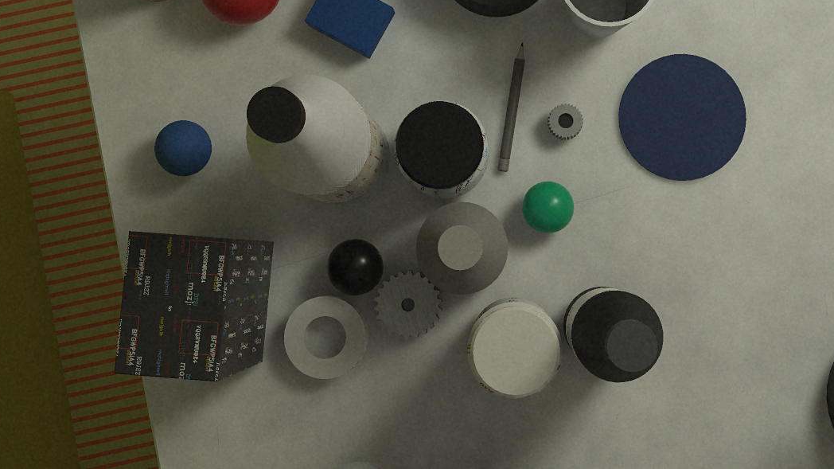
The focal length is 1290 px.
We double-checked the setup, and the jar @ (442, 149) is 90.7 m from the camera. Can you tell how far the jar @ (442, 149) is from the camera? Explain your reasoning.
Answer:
90.7 m can't be right, so I'll go by the picture.
True span ≈ 6.6 cm
Opposite edges: (394, 149), (488, 149)
Span in pixels = 488 - 394 = 94 px
Distance from the camera = focal length · true span / span in pixels = 1290 · 6.6 / 94 = 90.6 cm
